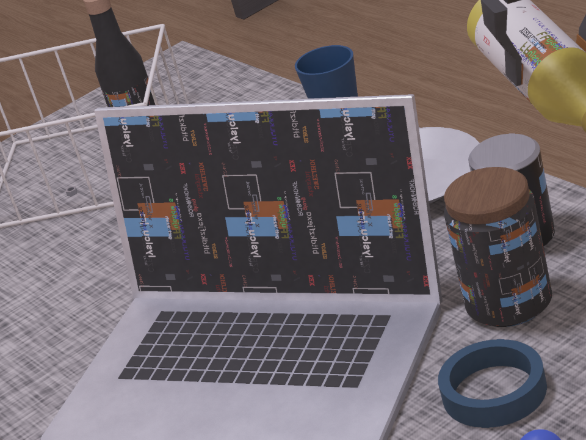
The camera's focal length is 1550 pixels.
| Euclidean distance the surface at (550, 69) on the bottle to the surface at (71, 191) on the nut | 3 feet. |
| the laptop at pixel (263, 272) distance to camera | 5 feet. |
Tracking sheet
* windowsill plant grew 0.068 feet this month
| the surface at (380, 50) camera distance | 12 feet. |
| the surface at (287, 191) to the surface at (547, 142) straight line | 6 feet. |
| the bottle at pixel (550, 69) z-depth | 4 feet. |
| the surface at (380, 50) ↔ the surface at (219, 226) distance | 7 feet. |
